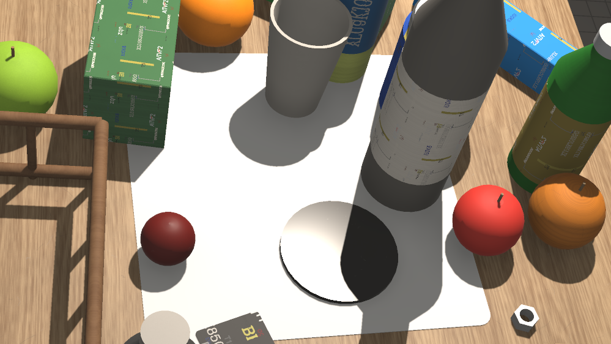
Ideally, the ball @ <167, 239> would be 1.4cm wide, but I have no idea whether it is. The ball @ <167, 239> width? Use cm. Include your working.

Distance from the camera ≈ 84.5 cm
Edges: (140, 239), (195, 239)
Apparent size = 195 − 140 = 55 px
Focal length ≈ 1080 px
True size = distance from the camera × apparent size / focal length = 84.5 × 55 / 1080 = 4.3 cm
